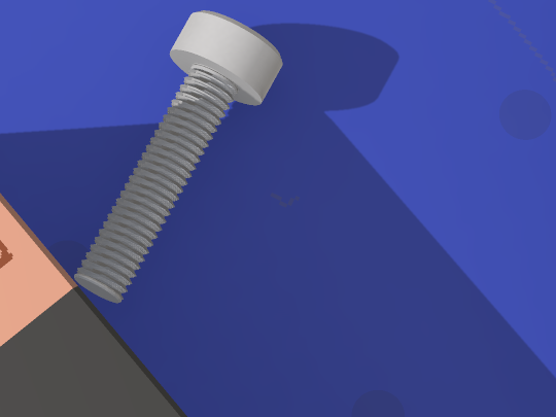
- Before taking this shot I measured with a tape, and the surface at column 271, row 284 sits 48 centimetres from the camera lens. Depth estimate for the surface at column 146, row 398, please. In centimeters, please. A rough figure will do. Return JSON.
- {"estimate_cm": 43}
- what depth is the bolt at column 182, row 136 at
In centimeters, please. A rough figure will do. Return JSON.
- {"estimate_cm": 47}
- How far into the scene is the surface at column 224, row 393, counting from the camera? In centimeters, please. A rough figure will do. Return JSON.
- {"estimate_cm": 48}
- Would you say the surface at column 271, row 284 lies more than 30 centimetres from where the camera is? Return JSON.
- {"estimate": true}
